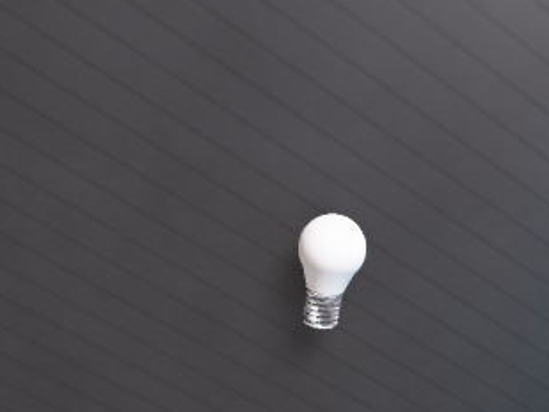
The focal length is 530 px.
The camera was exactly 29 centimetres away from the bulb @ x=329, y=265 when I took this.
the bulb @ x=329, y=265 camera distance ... 29 centimetres.
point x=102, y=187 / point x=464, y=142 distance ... 22 centimetres.
